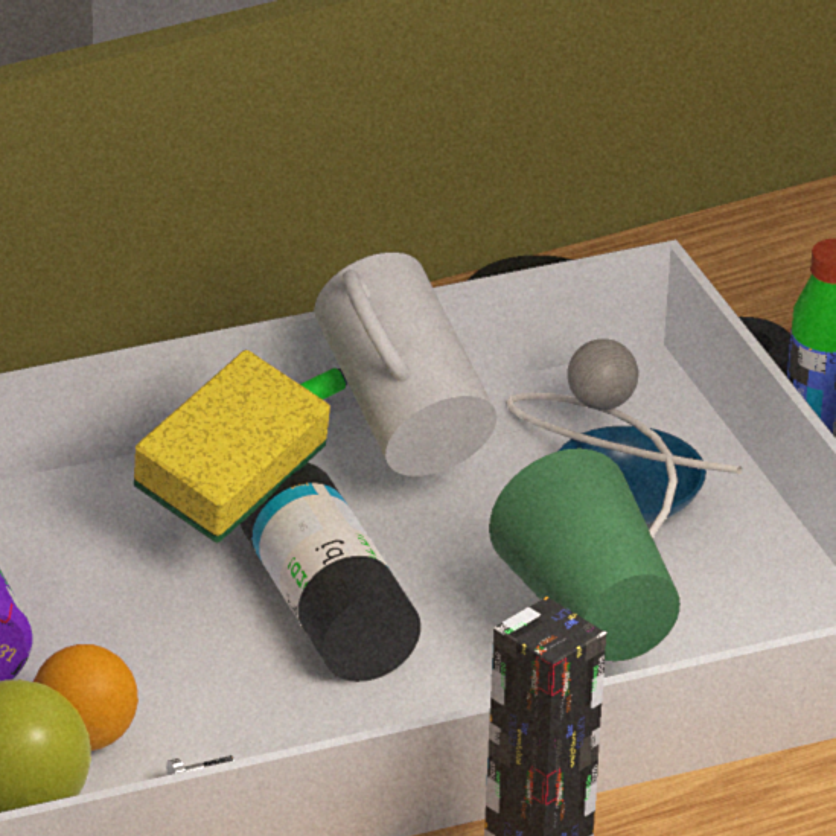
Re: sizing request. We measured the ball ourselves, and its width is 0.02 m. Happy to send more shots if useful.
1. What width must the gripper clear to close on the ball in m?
0.02 m.
